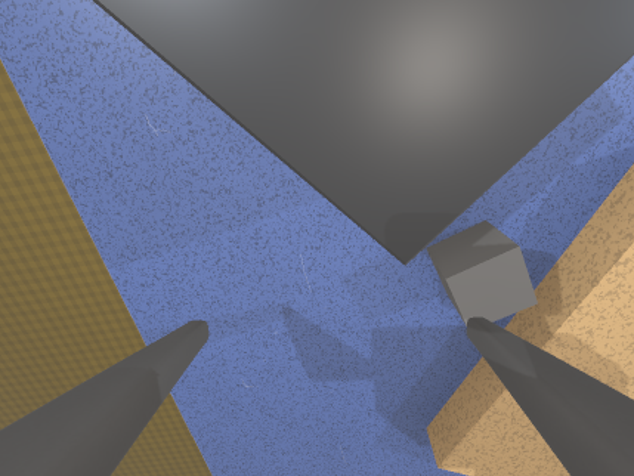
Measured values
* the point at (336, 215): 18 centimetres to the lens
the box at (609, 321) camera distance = 16 centimetres
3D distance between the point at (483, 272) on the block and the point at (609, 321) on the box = 8 centimetres
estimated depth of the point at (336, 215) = 18 centimetres
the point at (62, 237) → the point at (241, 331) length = 141 centimetres
